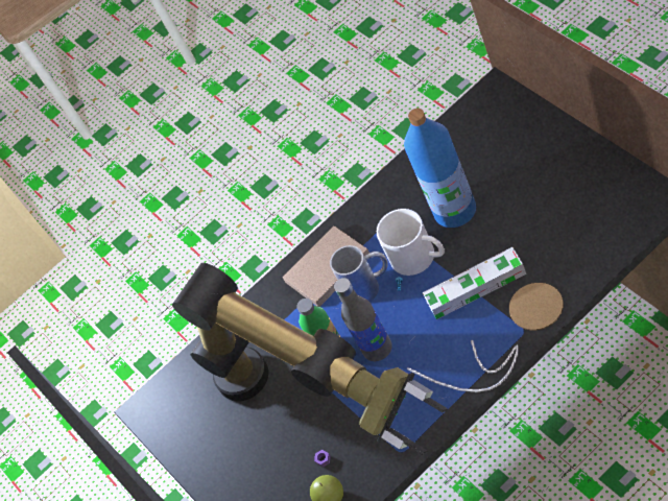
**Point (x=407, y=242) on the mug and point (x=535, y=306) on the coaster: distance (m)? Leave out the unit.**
0.31

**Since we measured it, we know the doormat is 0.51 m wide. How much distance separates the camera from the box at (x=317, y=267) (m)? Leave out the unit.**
2.89

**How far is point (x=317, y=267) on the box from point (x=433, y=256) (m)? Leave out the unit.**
0.24

